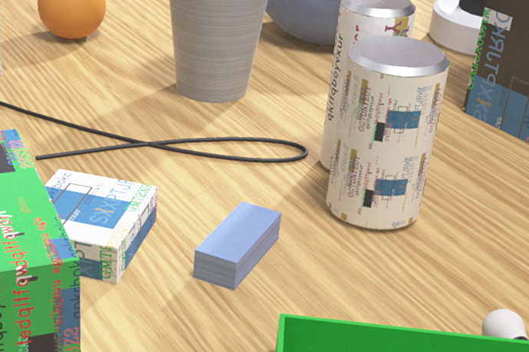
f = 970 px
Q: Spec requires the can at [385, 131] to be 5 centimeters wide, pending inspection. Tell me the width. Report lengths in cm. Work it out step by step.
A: Depth ≈ 65.5 cm
Edges: (337, 123), (432, 142)
Span in pixels = √((432 - 337)² + (142 - 123)²) = 97 px
Real span = depth · span in pixels / focal length = 65.5 · 97 / 970 = 6.5 cm
